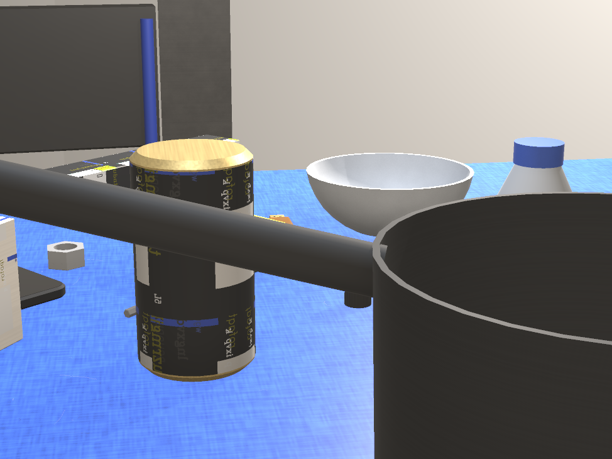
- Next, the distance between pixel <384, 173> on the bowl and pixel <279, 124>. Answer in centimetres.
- Approximately 276.1 cm
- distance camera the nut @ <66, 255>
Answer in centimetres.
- Approximately 76.3 cm
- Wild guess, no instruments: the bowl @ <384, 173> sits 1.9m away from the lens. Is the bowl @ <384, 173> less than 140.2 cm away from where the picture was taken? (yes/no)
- Yes
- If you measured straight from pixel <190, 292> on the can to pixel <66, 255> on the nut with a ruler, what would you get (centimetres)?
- Approximately 22.9 cm
